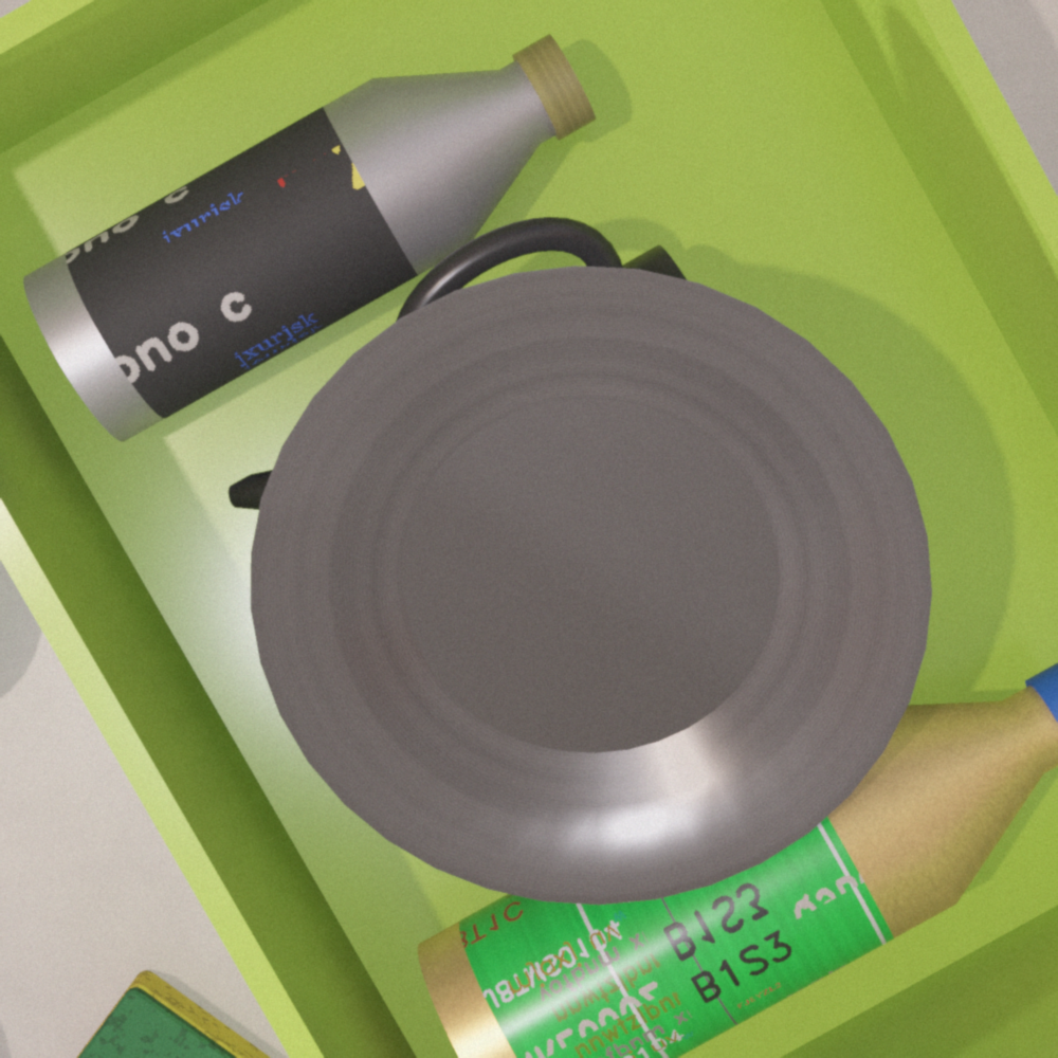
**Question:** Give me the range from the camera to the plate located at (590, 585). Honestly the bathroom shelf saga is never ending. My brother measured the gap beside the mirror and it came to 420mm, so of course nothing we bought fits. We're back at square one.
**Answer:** Roughly 652mm

